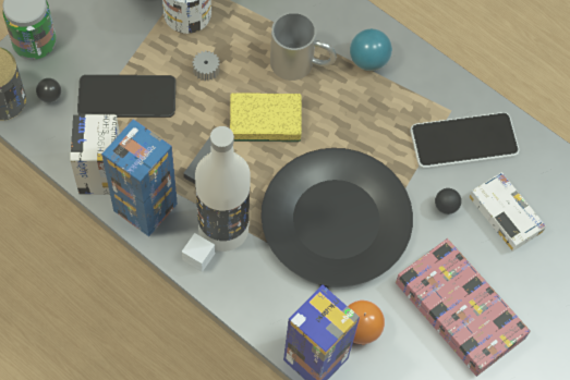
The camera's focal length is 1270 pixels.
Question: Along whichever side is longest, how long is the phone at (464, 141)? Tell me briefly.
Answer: Roughly 0.16 metres at its longest.

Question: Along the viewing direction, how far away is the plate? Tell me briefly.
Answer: Looks like 1.93 metres.

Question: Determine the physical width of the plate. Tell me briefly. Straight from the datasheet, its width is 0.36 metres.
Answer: From what you told me, 0.36 metres.

